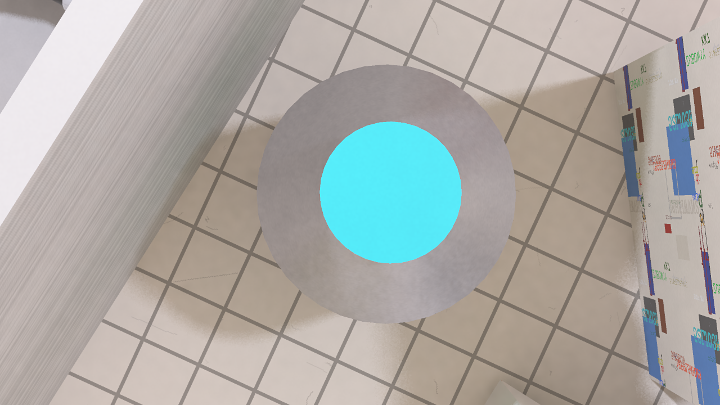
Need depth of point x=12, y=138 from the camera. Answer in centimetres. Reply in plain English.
19.3 cm from the camera.
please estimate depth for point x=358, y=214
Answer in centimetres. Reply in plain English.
The camera is 23.4 cm from point x=358, y=214.
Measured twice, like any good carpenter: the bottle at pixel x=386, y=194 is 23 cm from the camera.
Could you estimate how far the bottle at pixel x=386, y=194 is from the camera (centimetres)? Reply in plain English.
The stated value is 23 cm.
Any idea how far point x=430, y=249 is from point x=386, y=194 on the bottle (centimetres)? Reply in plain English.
I get 1.5 cm.
